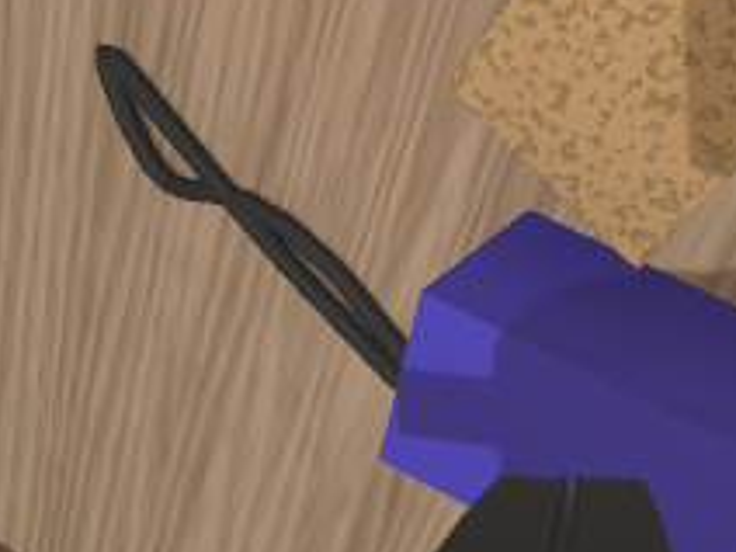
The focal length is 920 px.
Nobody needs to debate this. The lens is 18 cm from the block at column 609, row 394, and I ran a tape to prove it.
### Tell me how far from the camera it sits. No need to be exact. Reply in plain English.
The camera is 18 cm from the block at column 609, row 394.

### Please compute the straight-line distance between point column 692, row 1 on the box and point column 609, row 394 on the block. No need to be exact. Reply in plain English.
I get 8 cm.

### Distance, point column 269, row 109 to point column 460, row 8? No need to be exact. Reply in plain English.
I get 7 cm.

